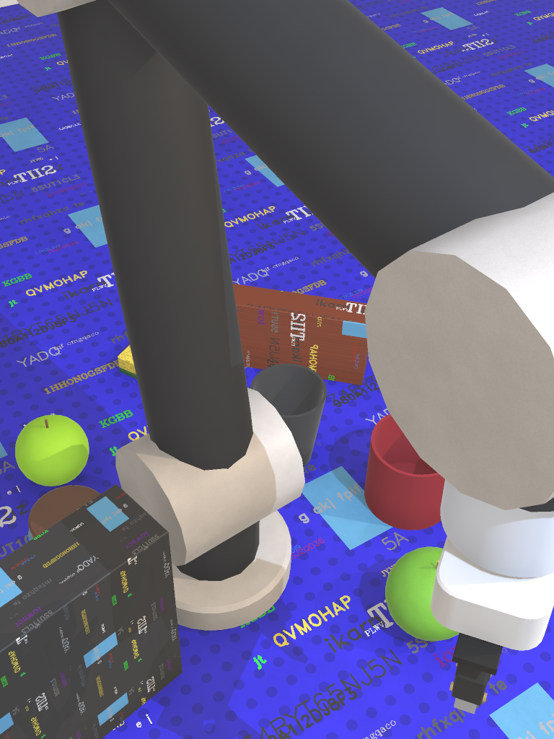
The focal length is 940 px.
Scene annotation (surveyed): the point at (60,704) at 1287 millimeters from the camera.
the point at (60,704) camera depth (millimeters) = 1287
